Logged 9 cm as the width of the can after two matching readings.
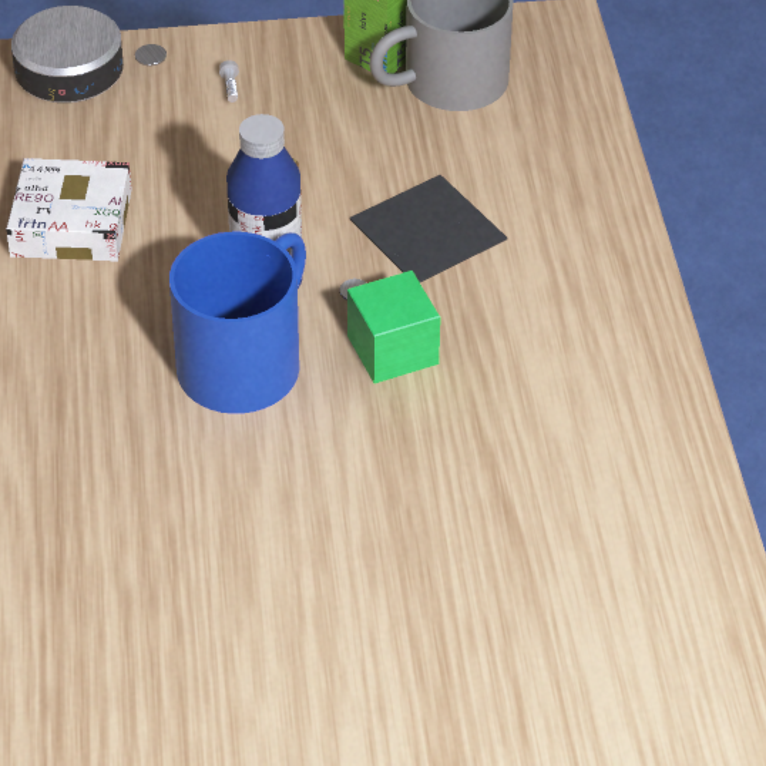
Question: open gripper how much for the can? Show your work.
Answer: Real size = 9.0 cm (from the question)
Answer: 9.0 cm
